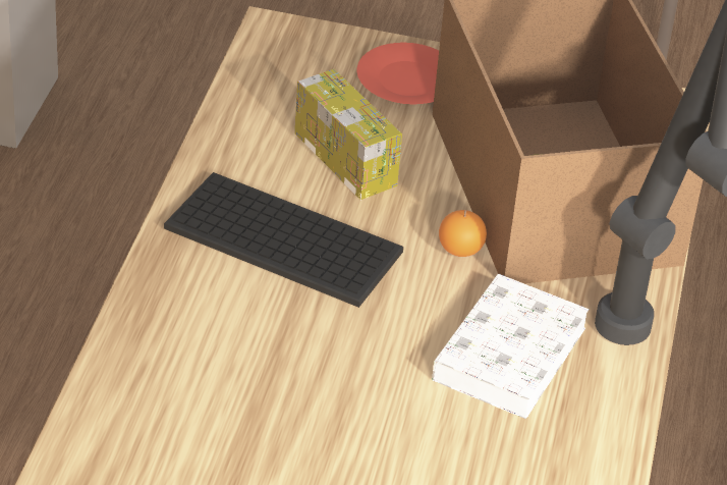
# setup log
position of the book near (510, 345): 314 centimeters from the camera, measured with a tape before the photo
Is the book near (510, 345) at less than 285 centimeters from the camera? no
